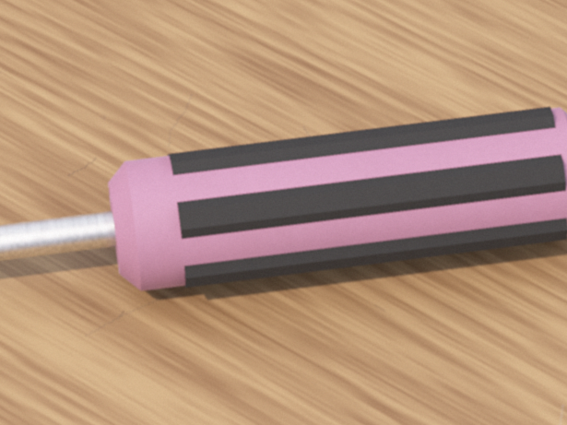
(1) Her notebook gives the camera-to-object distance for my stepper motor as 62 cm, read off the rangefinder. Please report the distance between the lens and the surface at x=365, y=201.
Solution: 60.6 cm
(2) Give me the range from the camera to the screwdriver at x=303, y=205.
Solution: 60.5 cm
